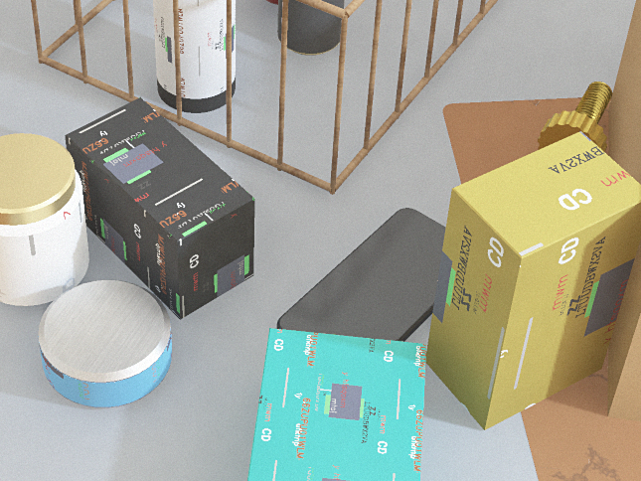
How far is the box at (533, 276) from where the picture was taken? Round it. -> The depth is 81 centimetres.
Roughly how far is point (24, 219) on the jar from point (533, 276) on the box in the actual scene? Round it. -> Close to 32 centimetres.
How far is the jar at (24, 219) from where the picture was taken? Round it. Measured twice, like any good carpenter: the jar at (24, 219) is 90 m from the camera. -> I think there's been a mix-up: it looks like 90 centimetres, not 90 m.
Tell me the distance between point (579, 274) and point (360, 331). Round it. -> About 17 centimetres.
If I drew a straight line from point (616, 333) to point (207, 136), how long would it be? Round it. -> I'd say 34 centimetres.
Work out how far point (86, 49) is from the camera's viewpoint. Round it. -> The depth is 115 centimetres.
